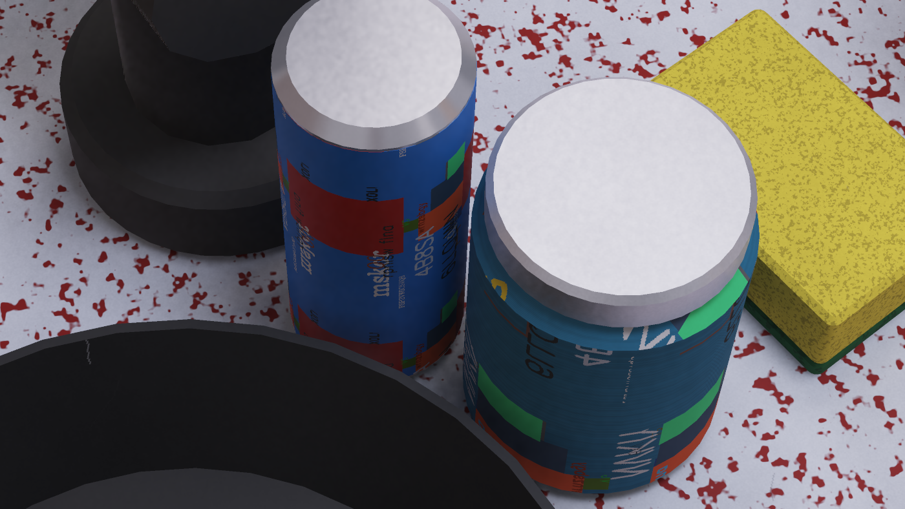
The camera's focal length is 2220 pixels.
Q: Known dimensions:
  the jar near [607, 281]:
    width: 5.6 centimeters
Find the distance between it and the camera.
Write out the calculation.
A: True span ≈ 5.6 cm (from the question)
Endpoints: (469, 248), (739, 321)
Span in pixels = √((739 - 469)² + (321 - 248)²) = 280 px
Depth = focal length · true span / span in pixels = 2220 · 5.6 / 280 = 44.4 cm
